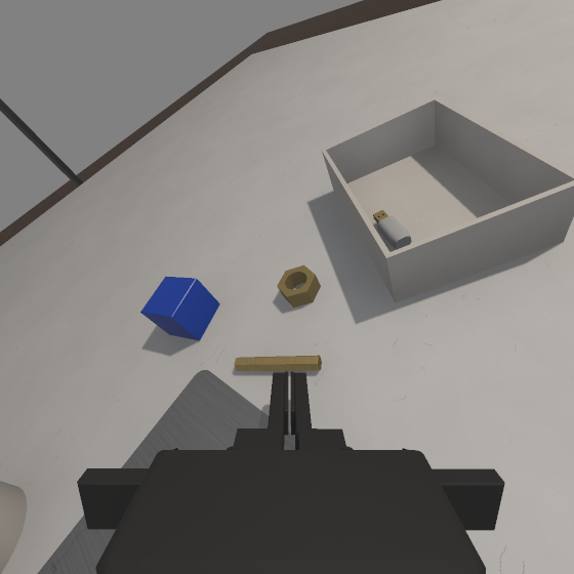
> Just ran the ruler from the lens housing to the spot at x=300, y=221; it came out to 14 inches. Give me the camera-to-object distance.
14 inches
